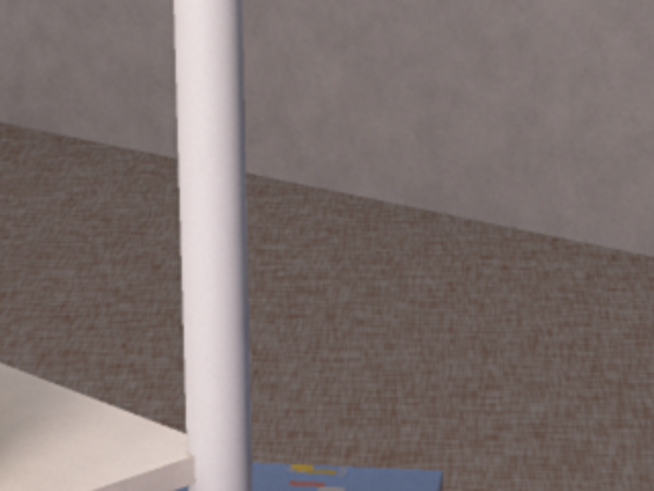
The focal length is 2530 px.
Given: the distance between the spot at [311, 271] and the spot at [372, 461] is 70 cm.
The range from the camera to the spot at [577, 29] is 342.7 cm.
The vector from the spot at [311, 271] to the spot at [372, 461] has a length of 70 cm.
